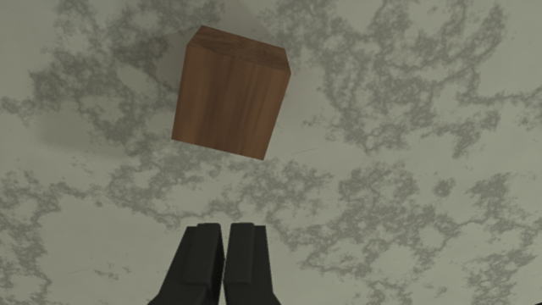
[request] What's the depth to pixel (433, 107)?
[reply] 22.6 cm
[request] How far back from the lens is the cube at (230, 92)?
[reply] 16.7 cm
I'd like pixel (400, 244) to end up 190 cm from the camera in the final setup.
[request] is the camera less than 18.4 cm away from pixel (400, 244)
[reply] No
